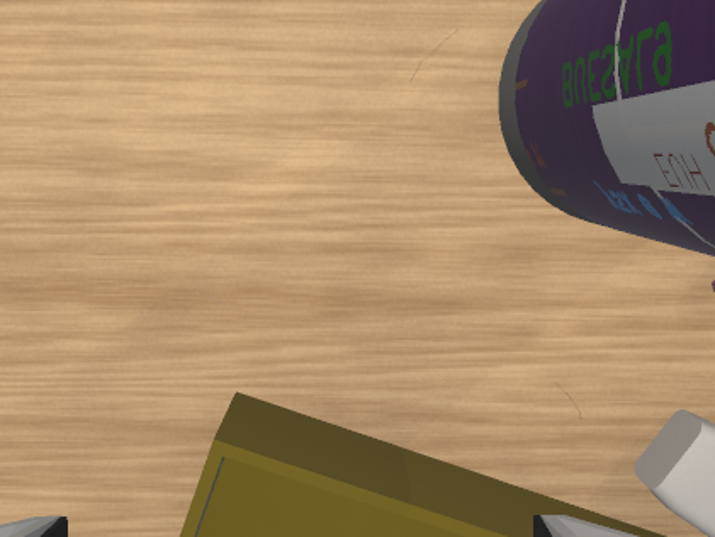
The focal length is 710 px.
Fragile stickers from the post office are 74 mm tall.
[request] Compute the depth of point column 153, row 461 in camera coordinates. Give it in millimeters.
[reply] 155 mm
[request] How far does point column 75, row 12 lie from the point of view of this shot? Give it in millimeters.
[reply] 140 mm
